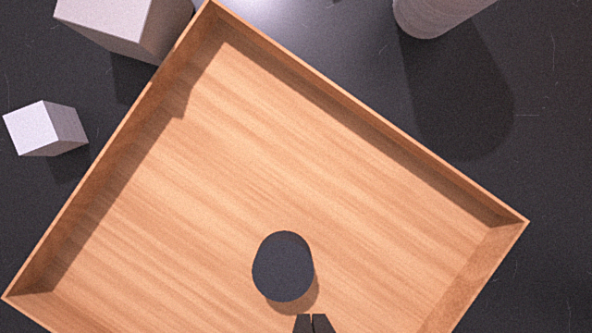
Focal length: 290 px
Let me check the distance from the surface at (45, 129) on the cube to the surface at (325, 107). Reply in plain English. About 18.8 cm, straight-line.
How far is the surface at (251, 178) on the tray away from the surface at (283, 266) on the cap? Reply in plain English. About 6.8 cm apart.
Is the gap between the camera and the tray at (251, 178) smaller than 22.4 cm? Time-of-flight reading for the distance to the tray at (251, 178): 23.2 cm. No
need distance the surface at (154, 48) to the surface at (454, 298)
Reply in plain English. It comes to 28.8 cm.
